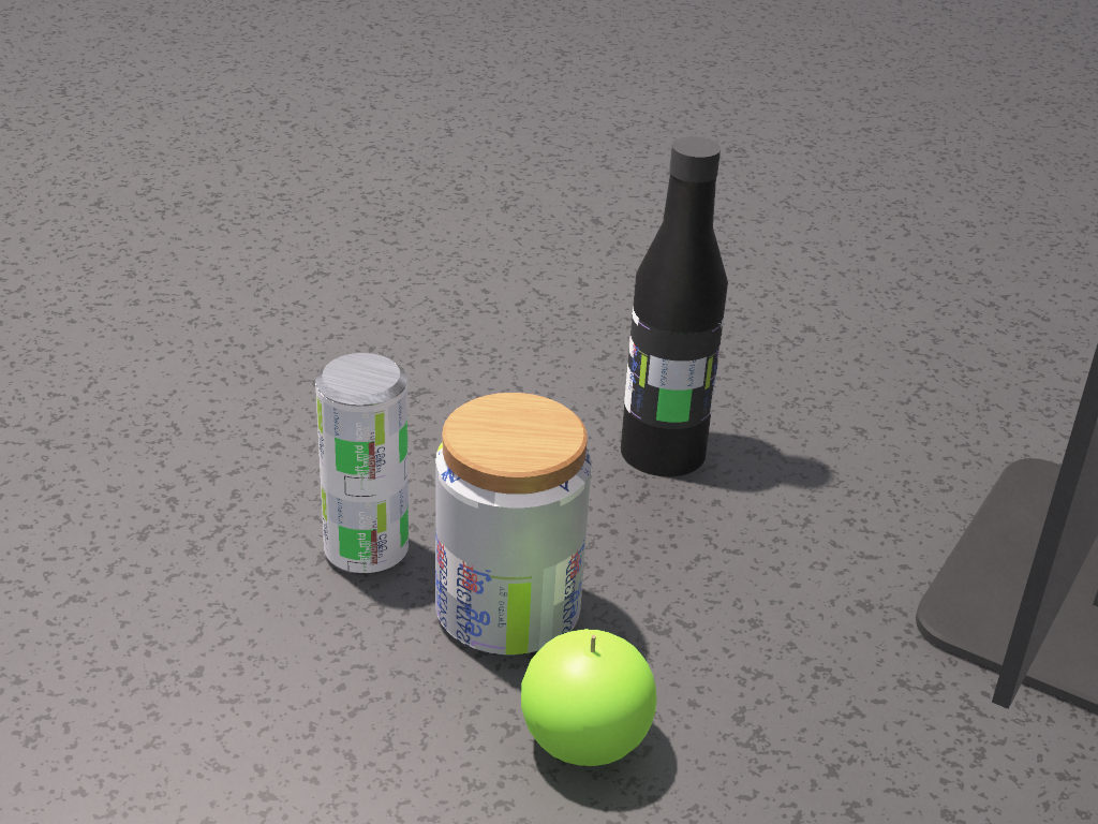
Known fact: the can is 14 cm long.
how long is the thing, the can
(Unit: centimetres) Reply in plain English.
The overall length of the can works out to 14 cm.
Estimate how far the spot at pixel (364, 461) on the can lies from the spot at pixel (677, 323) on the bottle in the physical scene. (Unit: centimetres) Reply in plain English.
The 3D distance between the spot at pixel (677, 323) on the bottle and the spot at pixel (364, 461) on the can comes to 23 cm.
